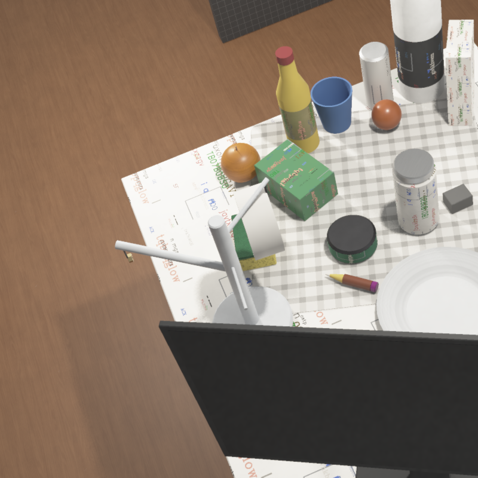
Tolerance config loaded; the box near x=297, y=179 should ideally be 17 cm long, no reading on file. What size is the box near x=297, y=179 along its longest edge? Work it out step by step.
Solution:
Depth ≈ 174.9 cm
Opposite edges: (266, 155), (327, 202)
Span in the image = √((327 − 266)² + (202 − 155)²) = 77 px
Focal length ≈ 970 px
Real span = depth × span in the image / focal length = 174.9 × 77 / 970 = 13.9 cm
